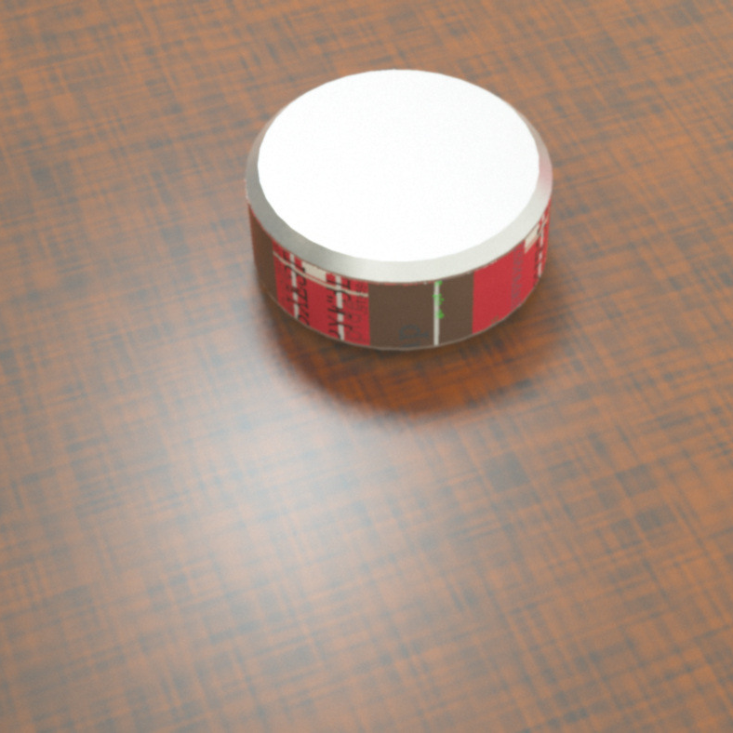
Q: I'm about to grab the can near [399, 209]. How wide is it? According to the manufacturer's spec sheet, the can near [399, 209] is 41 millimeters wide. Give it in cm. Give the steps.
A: Real size ≈ 4.1 cm (given)
No estimate is needed, so the answer is 4.1 cm.
